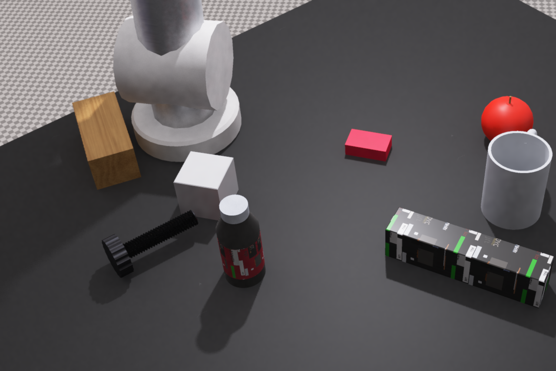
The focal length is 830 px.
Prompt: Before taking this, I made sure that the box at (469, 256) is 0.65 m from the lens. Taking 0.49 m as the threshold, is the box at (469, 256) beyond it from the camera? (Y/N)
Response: Y

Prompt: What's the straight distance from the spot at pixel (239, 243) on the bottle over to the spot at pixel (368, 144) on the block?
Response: 0.195 m

